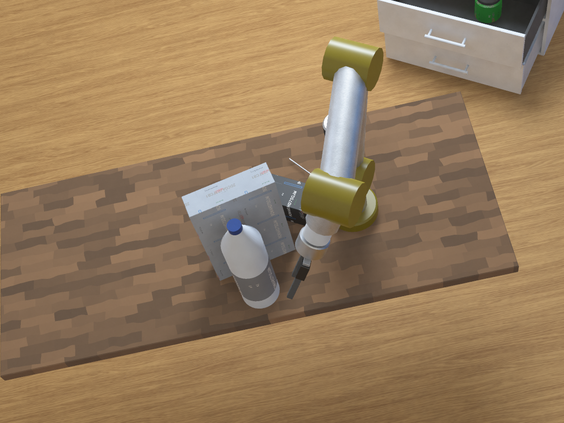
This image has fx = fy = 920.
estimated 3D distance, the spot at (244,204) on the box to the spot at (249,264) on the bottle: 0.13 metres
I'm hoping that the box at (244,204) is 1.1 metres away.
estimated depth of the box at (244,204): 1.91 metres
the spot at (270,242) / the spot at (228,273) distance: 0.13 metres
